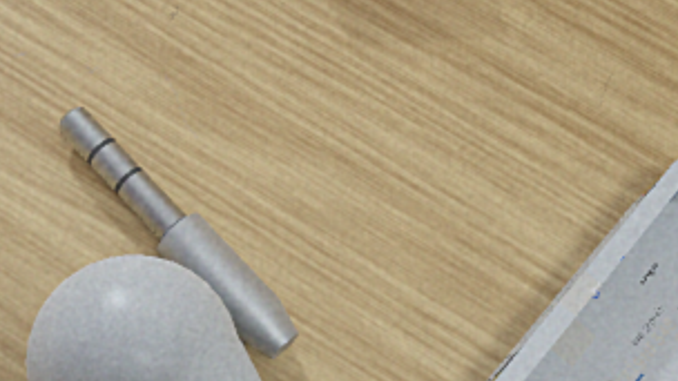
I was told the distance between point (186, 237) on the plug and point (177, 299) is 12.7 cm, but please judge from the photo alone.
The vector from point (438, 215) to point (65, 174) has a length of 7 cm.
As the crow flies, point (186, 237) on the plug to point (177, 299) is 2.9 cm.
